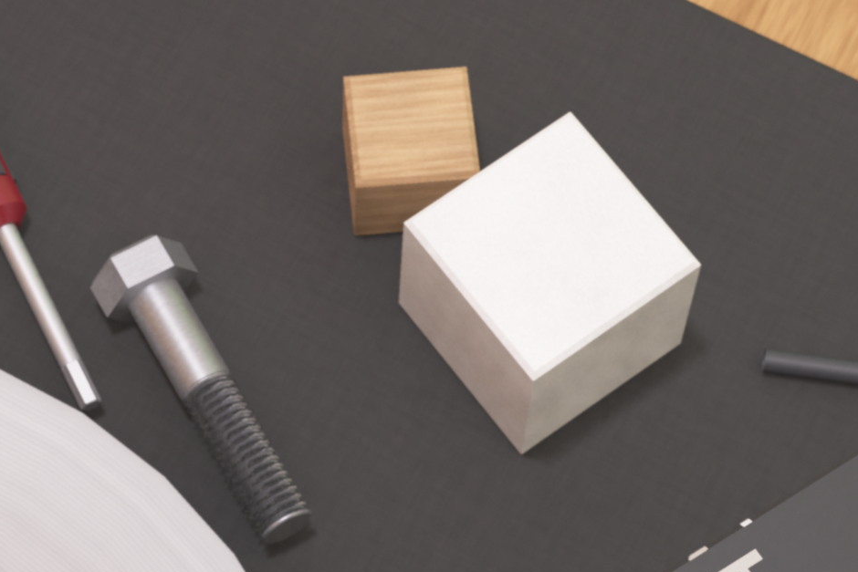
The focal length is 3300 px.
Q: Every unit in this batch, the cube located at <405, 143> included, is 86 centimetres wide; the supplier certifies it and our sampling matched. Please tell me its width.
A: 86 centimetres can't be right. It looks like about 2.7 centimetres.
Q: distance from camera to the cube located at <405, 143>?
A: ~69.4 centimetres
